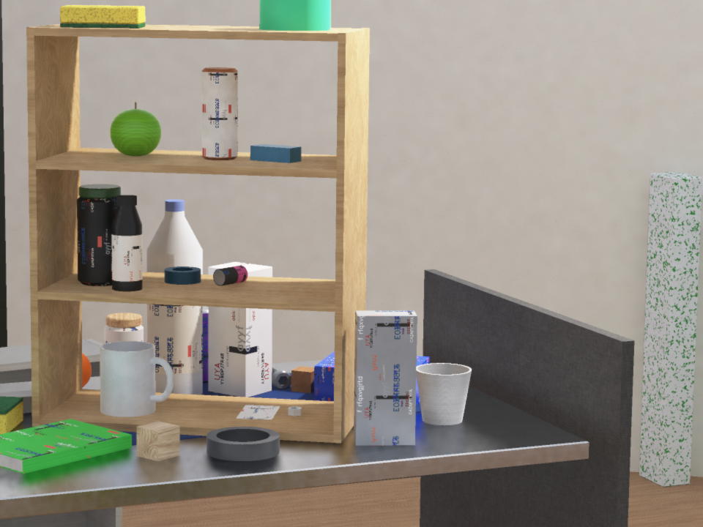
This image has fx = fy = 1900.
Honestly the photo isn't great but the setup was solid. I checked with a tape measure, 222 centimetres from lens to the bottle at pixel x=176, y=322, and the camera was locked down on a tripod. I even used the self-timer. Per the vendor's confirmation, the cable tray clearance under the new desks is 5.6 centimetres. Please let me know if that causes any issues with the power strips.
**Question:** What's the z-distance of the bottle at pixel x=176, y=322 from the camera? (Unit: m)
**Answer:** 2.22 meters.

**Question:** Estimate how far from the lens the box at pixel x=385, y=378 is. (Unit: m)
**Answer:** Depth: 2.02 meters.

